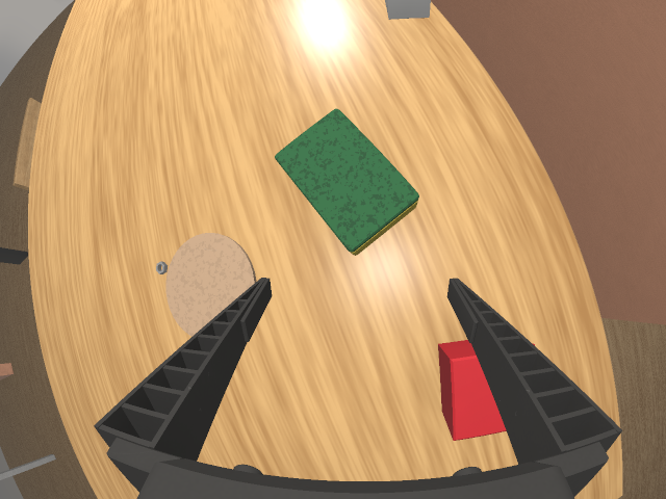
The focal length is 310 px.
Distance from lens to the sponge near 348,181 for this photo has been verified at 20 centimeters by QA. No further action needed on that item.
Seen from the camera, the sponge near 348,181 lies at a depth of 20 centimeters.
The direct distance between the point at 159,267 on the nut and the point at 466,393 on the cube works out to 25.4 centimeters.
